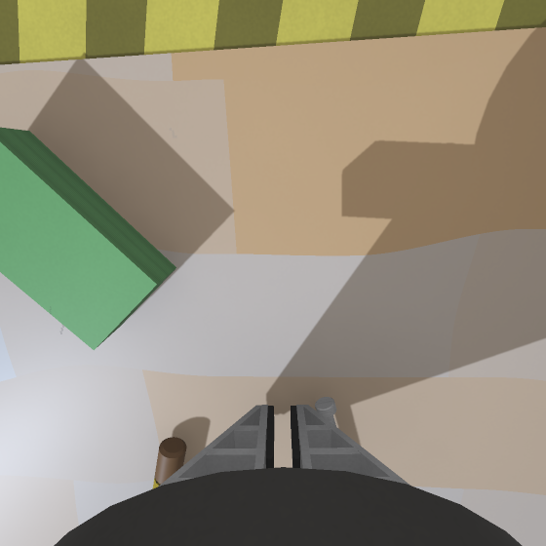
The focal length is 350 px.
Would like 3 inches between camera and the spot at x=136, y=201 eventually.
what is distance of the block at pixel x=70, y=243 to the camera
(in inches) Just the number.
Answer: 3.1
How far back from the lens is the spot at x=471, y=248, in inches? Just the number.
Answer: 3.4
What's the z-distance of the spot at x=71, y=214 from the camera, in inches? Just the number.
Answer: 3
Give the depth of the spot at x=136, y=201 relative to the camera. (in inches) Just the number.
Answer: 3.5
